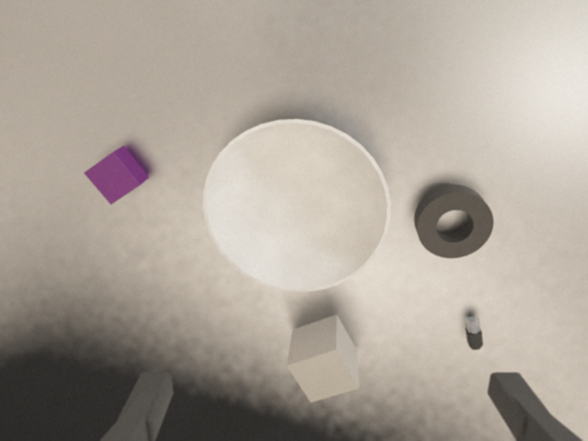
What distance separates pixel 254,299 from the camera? roughly 46.2 centimeters
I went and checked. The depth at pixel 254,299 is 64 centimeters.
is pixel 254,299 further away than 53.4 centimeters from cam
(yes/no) yes
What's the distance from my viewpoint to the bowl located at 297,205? roughly 56.2 centimeters
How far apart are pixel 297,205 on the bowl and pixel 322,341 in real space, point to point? roughly 19.4 centimeters
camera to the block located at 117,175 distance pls roughly 54.2 centimeters
